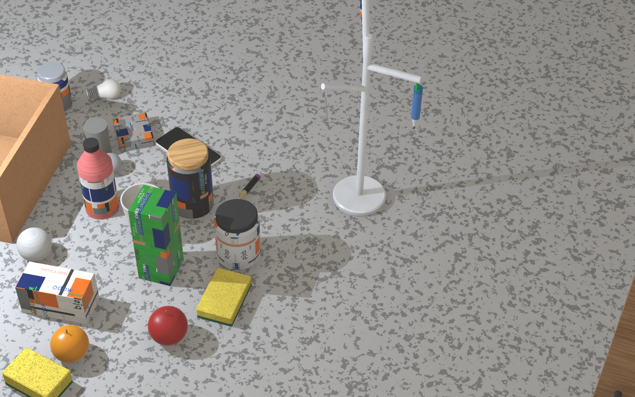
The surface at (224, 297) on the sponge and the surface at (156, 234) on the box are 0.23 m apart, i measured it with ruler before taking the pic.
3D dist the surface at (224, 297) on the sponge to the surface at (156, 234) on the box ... 0.23 m.
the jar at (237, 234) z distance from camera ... 2.69 m.
